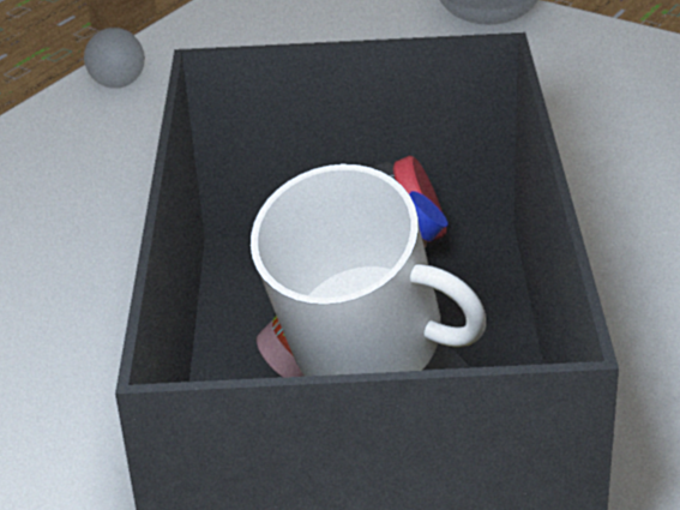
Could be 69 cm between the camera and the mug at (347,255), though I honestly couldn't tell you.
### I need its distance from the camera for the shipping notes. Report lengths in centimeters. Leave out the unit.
83.3

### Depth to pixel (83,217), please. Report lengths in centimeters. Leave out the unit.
117.1

